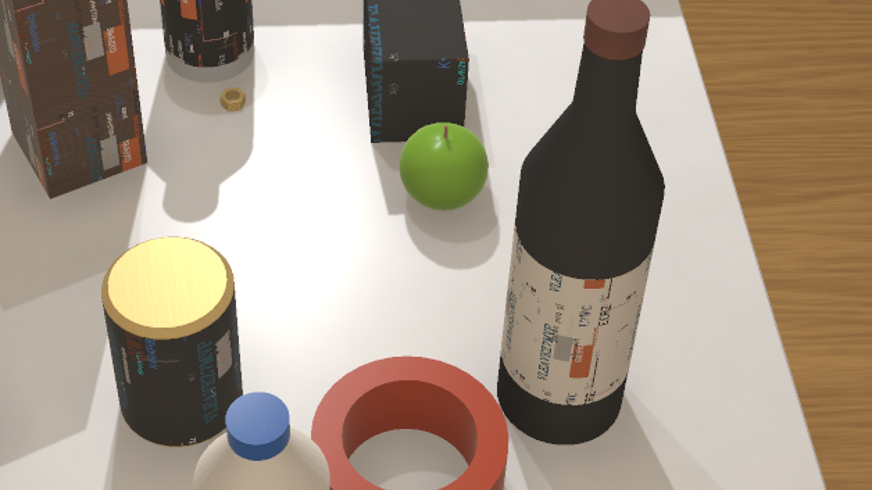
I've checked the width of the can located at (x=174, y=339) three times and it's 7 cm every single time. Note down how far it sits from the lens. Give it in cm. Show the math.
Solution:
Actual size ≈ 7.0 cm, as given
Endpoints: (109, 347), (238, 337)
Size in the image = √((238 − 109)² + (347 − 337)²) = 129 px
Focal length ≈ 1550 px
Depth = focal length × actual size ÷ size in the image = 1550 × 7.0 ÷ 129 = 84.1 cm
